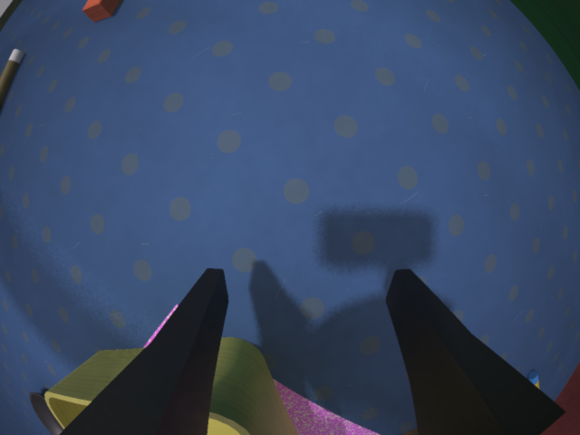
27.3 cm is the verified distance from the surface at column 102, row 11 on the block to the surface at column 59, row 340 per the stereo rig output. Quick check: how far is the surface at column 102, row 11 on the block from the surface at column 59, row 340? 27.3 cm.
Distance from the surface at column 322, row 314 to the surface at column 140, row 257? 10.8 cm.
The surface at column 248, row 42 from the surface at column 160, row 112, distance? 6.8 cm.
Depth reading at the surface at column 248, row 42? 12.3 cm.
